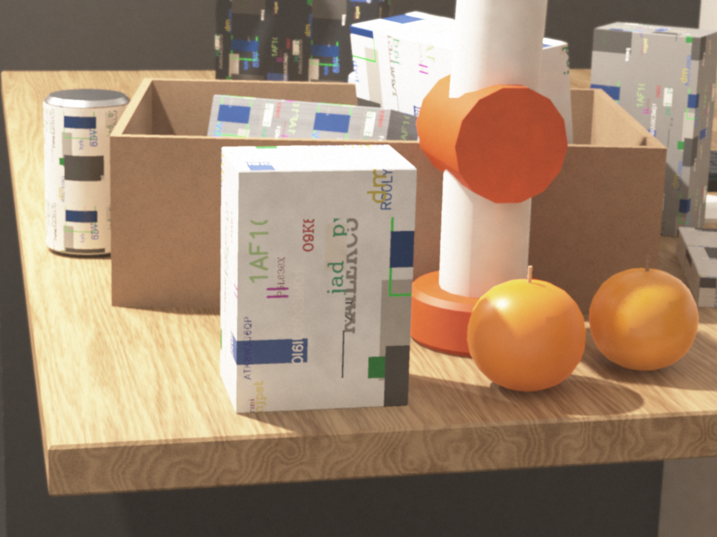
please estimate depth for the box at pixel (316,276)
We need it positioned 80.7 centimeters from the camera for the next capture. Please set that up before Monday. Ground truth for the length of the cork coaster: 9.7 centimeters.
94.9 centimeters.
